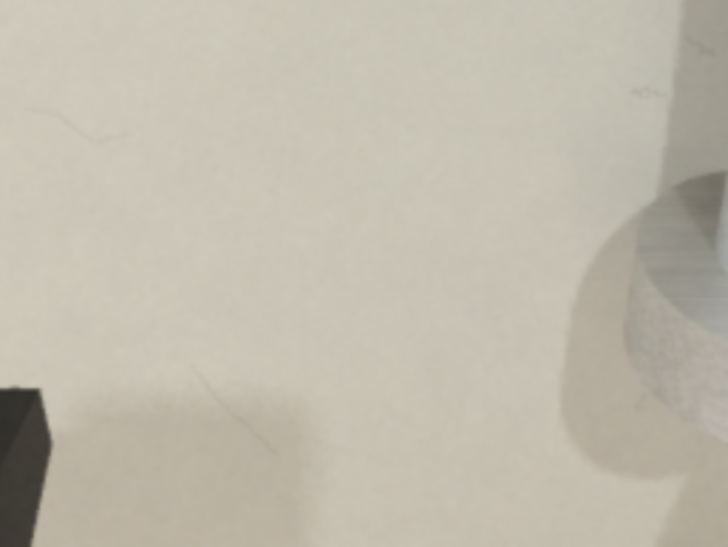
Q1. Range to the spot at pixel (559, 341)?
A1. 16.6 cm.

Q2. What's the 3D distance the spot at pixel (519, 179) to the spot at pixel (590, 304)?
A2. 2.3 cm.

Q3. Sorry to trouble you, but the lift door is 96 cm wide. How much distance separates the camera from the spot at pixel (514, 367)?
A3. 16.9 cm.

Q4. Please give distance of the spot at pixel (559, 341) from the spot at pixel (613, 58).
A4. 4.5 cm.

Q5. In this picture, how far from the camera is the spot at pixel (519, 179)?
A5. 15 cm.

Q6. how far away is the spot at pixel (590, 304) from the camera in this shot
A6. 16.2 cm.

